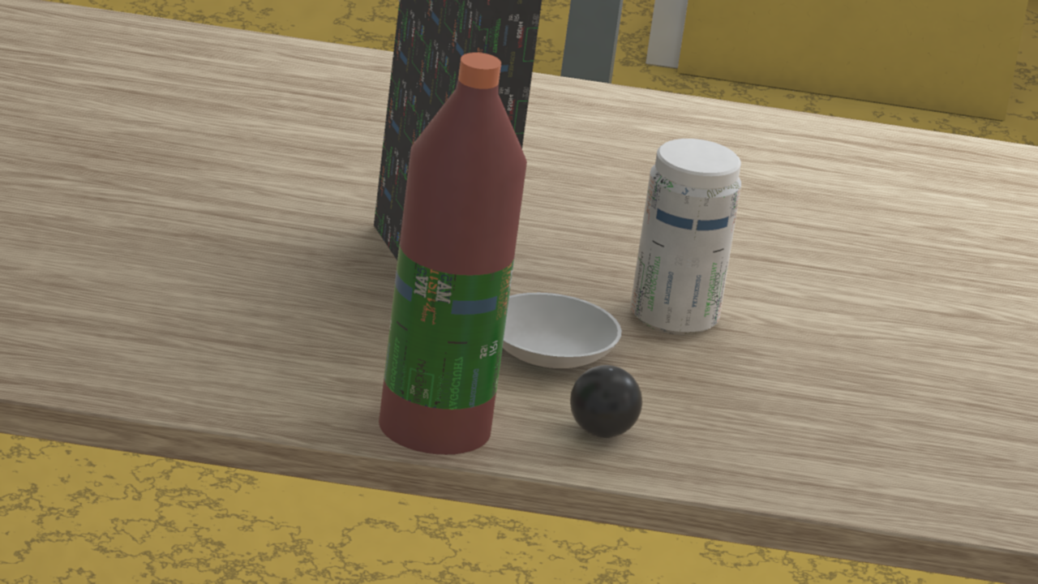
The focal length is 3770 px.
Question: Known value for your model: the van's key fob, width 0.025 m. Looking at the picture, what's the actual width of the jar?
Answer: 0.07 m

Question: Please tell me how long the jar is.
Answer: 0.16 m

